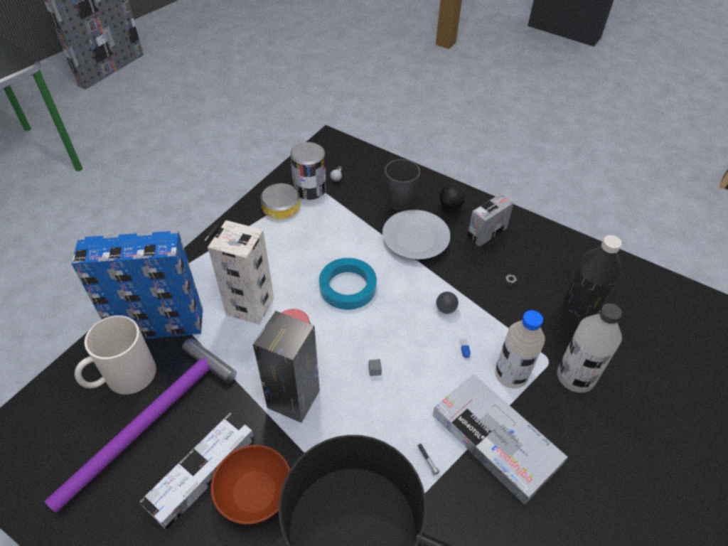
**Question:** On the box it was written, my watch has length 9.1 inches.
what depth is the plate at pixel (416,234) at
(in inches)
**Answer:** 51.3 inches

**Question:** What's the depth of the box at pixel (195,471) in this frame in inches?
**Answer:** 36.7 inches

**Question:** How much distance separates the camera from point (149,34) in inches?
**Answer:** 120.3 inches

